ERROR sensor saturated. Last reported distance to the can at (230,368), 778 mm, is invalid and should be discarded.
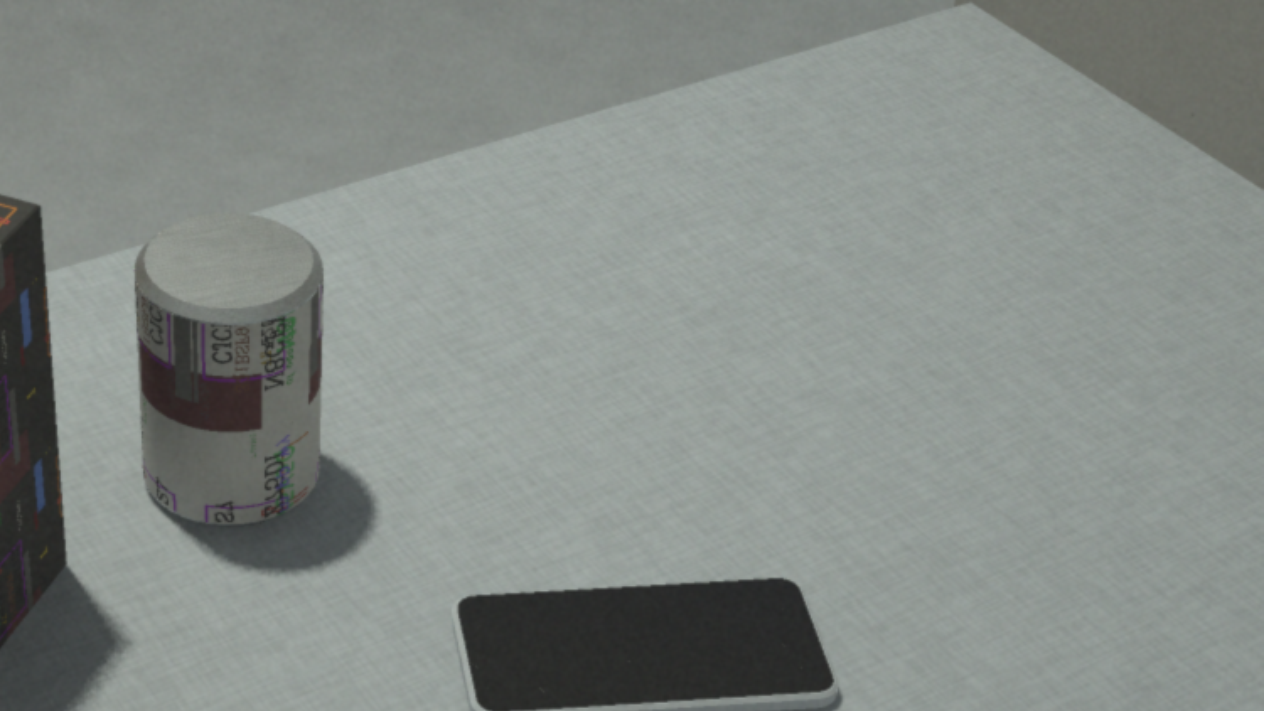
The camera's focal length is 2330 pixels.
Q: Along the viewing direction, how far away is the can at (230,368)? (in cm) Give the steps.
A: Real size: about 12.7 cm
Endpoints: (229, 213), (229, 526)
Apparent size = 526 - 213 = 313 px
Distance = focal length * real size / apparent size = 2330 * 12.7 / 313 = 94.5 cm
